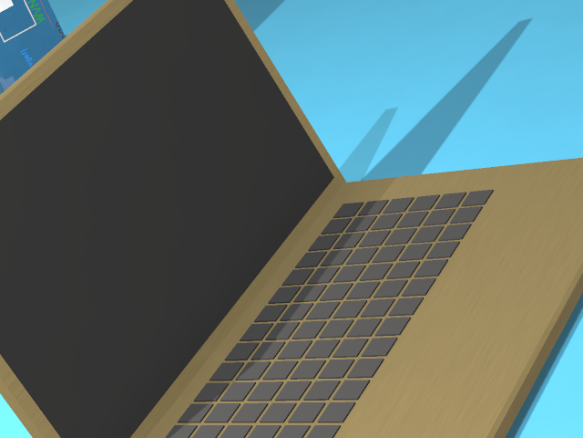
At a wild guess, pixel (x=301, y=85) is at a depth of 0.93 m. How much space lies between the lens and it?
About 1.318 m from the camera.
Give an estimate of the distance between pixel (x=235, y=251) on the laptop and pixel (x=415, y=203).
That's roughly 0.122 m.
